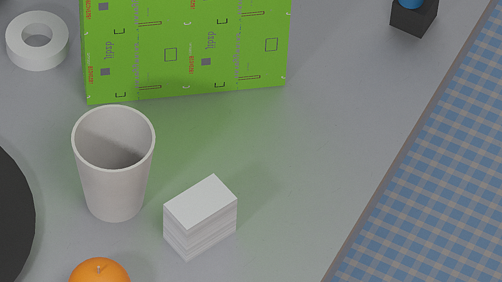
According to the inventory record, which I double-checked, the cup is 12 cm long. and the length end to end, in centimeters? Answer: 12
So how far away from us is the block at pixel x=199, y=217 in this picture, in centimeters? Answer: 215
